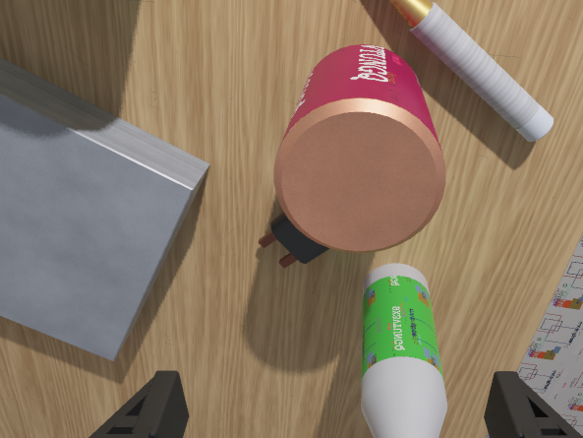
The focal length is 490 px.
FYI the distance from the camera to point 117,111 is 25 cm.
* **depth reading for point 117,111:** 25 cm
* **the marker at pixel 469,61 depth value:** 19.9 cm
